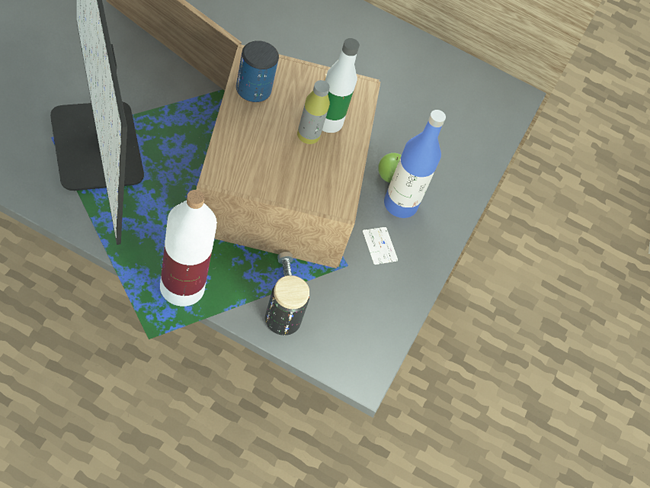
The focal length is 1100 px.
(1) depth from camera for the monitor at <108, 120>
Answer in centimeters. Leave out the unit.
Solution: 199
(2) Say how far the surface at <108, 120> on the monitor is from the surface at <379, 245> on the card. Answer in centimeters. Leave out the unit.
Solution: 64
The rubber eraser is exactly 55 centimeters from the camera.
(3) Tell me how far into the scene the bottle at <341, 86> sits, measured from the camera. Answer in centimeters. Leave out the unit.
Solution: 212
